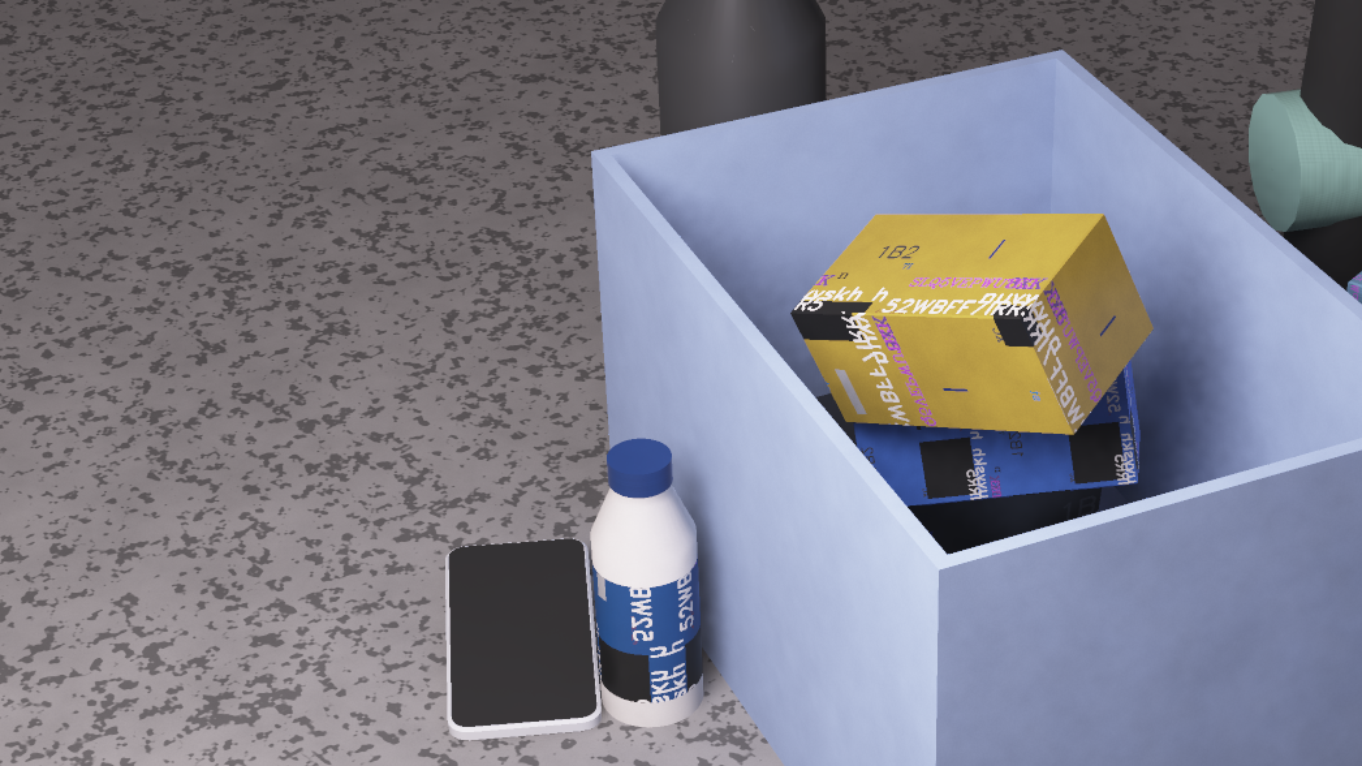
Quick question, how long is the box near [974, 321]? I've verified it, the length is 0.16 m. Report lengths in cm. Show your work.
Real size ≈ 16.0 cm (given)
No estimate is needed, so the answer is 16.0 cm.
